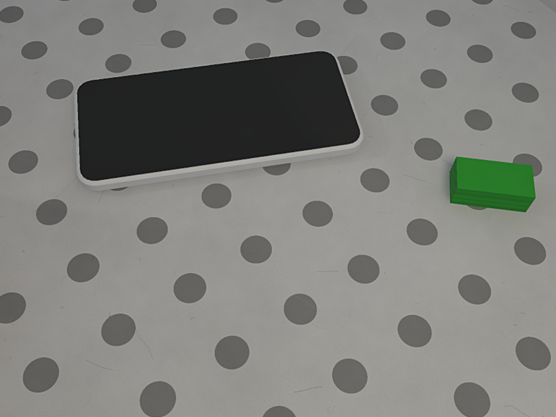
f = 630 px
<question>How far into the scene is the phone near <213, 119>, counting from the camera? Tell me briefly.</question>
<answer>The phone near <213, 119> sits about 34.9cm away.</answer>
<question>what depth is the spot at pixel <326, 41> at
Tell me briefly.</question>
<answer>39.5cm from the camera.</answer>
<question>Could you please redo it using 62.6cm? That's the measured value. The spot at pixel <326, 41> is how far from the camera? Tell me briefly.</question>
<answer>62.6cm from the camera.</answer>
